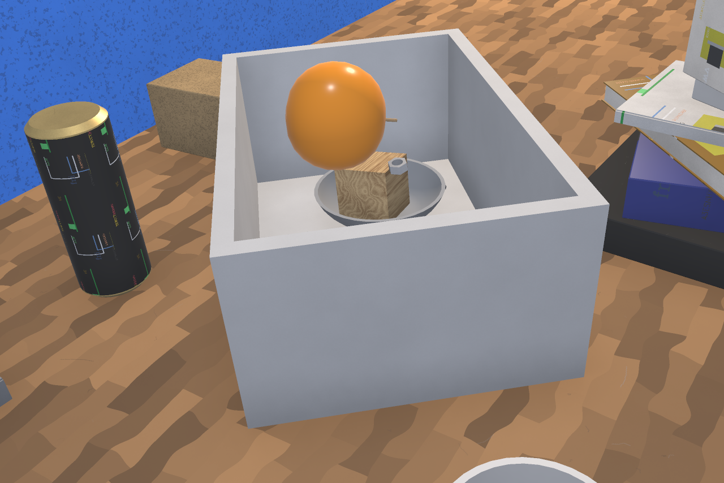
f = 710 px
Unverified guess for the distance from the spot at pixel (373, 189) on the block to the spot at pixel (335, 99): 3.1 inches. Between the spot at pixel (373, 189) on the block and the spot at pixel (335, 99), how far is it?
About 3.2 inches.

